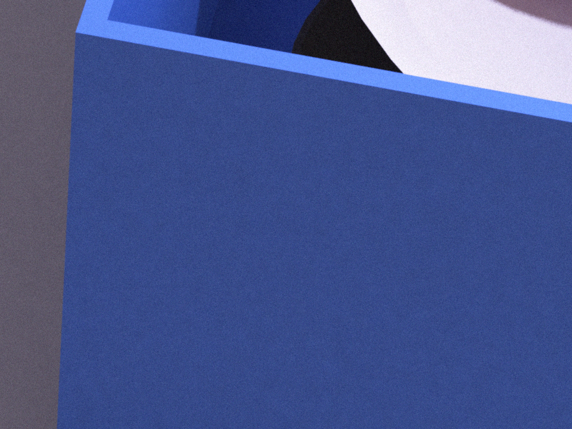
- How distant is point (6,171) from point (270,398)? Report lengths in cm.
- 21.7cm
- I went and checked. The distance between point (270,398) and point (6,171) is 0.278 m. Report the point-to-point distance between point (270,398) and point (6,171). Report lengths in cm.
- 27.8cm
